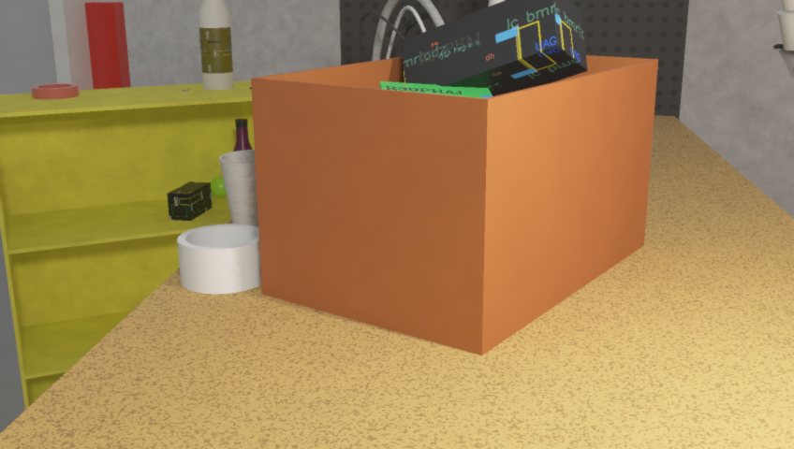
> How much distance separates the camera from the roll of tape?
~892 millimeters
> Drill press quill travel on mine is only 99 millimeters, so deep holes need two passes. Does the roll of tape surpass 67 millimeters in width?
Yes
